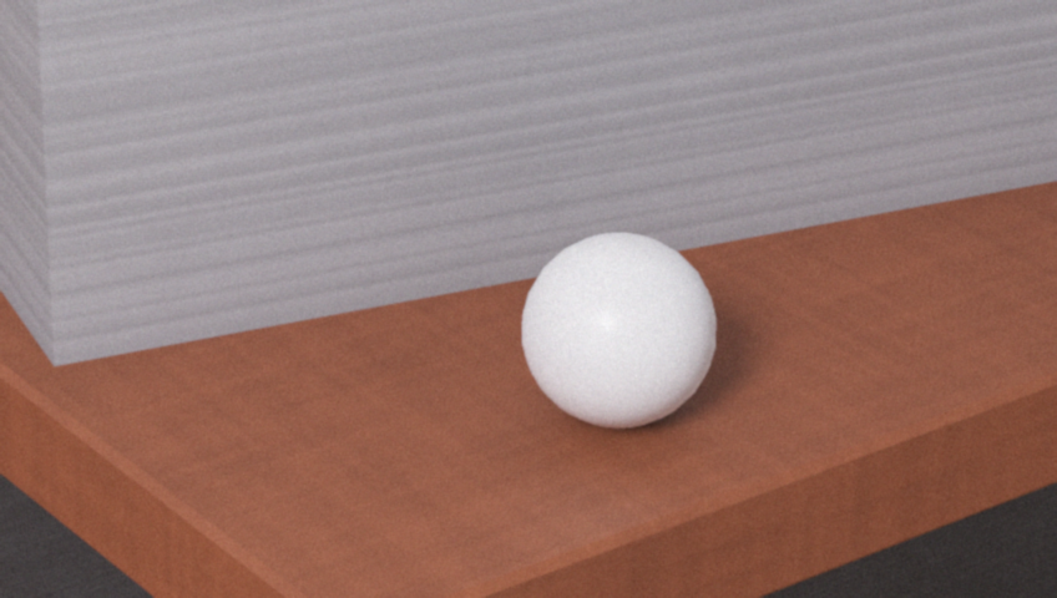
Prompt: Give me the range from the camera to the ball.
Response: about 86.7 centimeters

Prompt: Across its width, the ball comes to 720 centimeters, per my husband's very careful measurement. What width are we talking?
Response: I think there's been a mix-up: it looks like 4.2 centimeters, not 720 centimeters.

